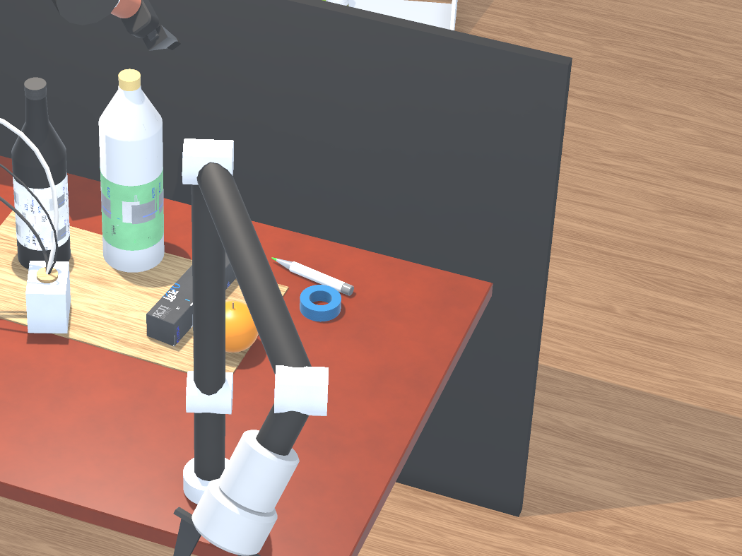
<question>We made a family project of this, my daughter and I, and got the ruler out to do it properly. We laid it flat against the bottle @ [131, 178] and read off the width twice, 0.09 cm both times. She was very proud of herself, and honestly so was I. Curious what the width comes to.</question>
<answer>Roughly 0.09 meters. The 0.09 cm figure must have the wrong number or unit.</answer>
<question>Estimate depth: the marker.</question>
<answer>3.59 meters.</answer>
